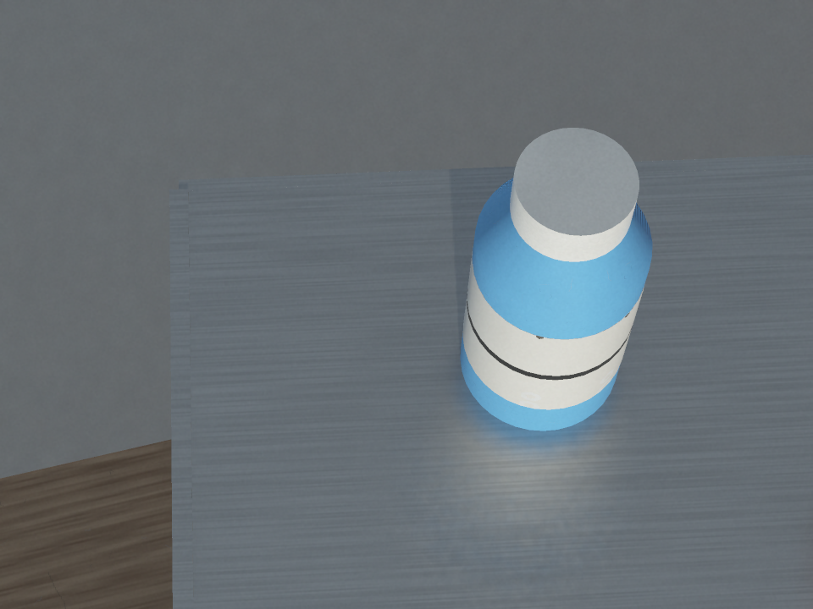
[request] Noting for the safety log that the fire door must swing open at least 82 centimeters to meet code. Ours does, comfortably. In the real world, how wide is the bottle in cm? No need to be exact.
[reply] 4
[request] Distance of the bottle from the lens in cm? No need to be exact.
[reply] 46
